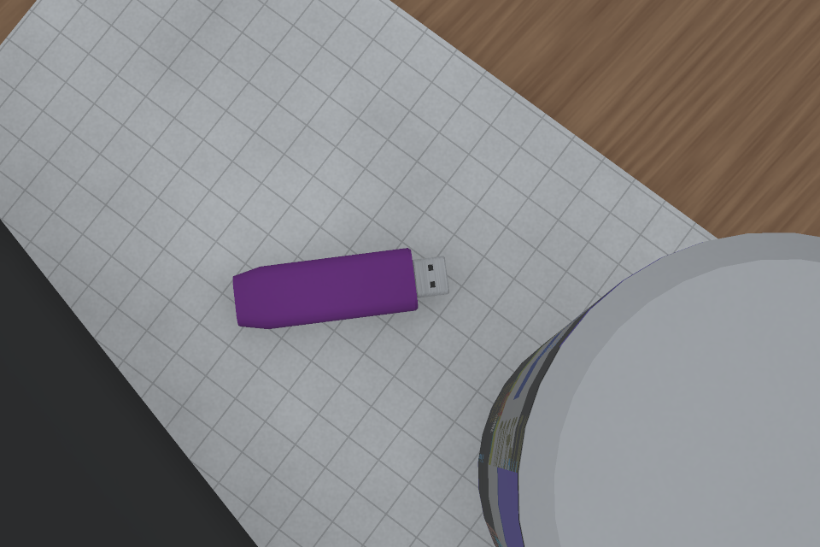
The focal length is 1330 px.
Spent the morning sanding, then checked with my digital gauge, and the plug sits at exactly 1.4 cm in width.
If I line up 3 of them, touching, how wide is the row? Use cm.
4.2 cm
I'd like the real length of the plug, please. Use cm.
4.7 cm
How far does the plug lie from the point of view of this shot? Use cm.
29.4 cm
